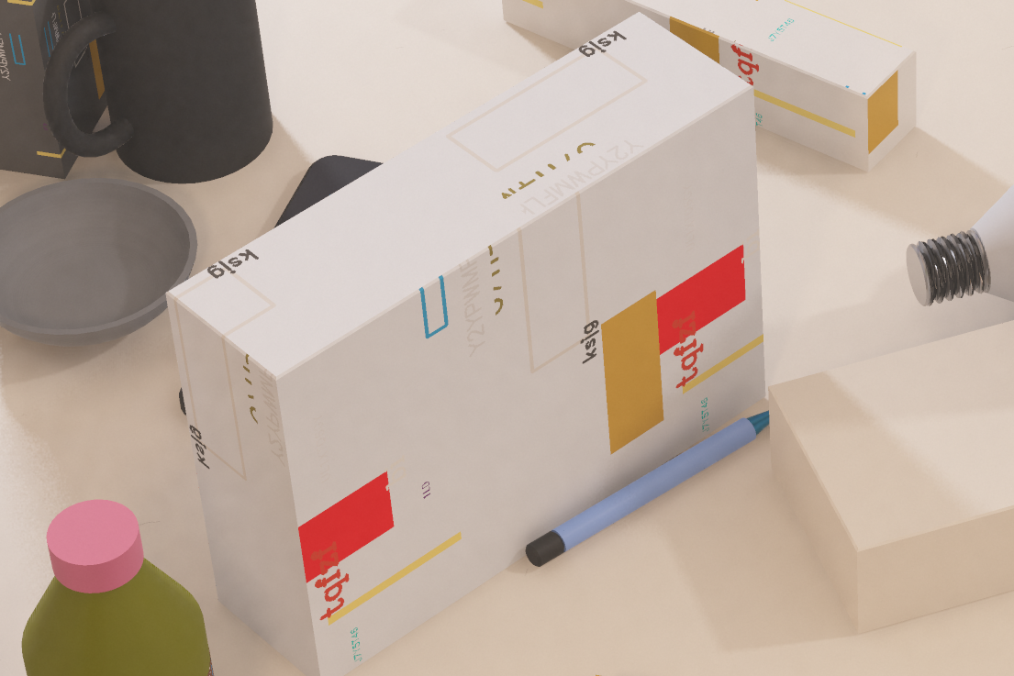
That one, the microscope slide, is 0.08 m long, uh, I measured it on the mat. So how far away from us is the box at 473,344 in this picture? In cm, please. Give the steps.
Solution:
Physical size ≈ 23.6 cm
Edges: (204, 514), (757, 186)
Size in pixels = √((757 − 204)² + (514 − 186)²) = 643 px
Focal length ≈ 4130 px
Distance = focal length × physical size ÷ size in pixels = 4130 × 23.6 ÷ 643 = 151.6 cm
